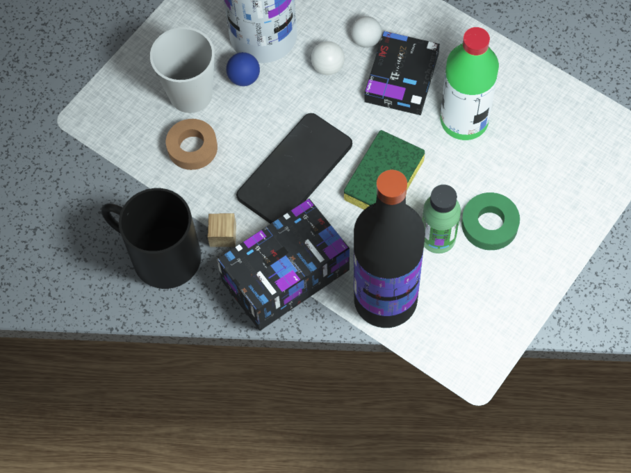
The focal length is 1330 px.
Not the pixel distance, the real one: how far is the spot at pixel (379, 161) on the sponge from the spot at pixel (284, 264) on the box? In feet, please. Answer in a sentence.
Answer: My estimate is 0.6 feet.
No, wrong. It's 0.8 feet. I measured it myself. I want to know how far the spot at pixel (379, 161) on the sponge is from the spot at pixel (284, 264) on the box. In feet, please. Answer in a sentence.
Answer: It's 0.8 feet.
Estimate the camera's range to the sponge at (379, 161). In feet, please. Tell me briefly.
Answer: 6.7 feet.
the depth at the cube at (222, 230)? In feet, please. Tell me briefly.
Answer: Depth: 6.5 feet.
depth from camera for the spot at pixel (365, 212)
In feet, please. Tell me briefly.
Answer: 5.7 feet.
